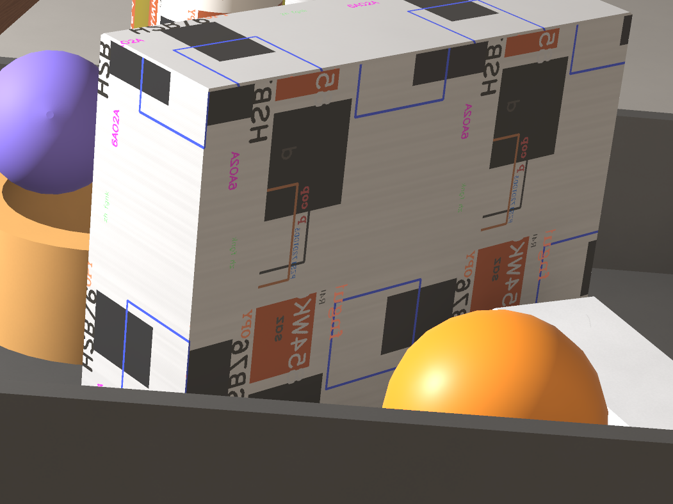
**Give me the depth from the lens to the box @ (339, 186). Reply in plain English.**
I'd estimate 752 mm.

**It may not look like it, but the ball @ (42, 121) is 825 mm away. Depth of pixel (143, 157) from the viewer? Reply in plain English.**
That's 732 mm.

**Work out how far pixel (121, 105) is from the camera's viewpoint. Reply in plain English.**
The camera is 736 mm from pixel (121, 105).

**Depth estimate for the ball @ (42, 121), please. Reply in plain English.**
The depth is 825 mm.

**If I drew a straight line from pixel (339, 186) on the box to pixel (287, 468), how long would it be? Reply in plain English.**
It comes to 129 mm.

